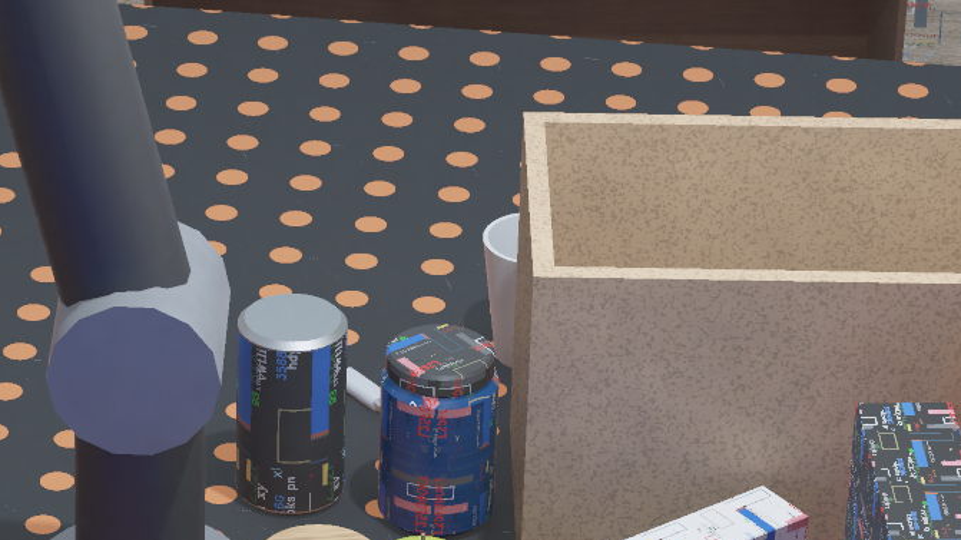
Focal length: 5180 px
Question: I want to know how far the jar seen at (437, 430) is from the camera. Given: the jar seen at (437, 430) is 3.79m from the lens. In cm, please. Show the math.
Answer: Distance: about 379.0 cm (as stated)
So the depth is 379.0 cm.
